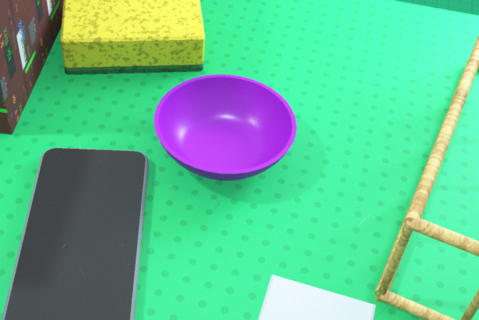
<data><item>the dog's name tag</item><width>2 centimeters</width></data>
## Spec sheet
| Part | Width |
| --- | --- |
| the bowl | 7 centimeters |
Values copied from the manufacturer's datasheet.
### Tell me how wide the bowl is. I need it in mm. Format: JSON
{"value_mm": 70}

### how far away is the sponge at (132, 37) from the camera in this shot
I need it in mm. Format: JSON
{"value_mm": 383}

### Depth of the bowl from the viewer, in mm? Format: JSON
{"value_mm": 369}

